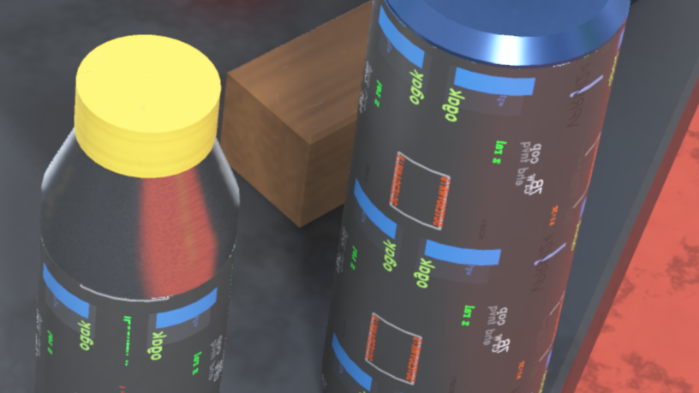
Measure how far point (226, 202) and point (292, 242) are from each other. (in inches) About 4.1 inches apart.
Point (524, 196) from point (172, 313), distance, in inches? About 3.2 inches, straight-line.
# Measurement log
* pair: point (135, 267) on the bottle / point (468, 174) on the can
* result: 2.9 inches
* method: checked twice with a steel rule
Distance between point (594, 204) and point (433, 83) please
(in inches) It comes to 6.4 inches.
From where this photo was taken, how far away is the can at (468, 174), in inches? 23.2 inches.
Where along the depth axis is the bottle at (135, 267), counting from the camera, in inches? 23.5 inches from the camera.
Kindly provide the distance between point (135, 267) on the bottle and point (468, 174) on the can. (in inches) From what you told me, 2.9 inches.
